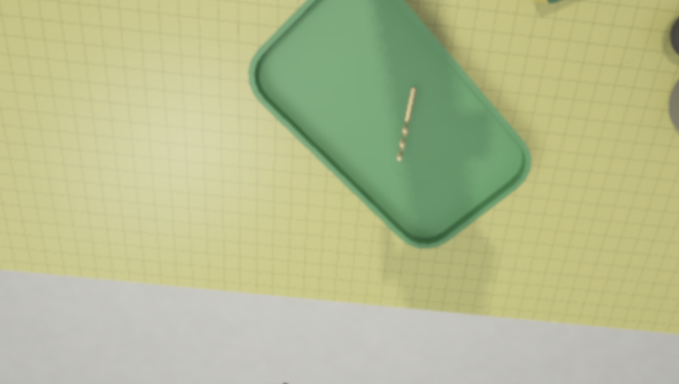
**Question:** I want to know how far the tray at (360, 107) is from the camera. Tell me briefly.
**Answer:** About 36 cm.

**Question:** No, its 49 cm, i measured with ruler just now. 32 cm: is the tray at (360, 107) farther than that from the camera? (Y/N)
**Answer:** Y

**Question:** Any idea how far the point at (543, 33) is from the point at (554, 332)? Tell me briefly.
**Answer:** 204 cm

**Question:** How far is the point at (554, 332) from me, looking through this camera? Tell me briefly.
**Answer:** 211 cm from the camera.

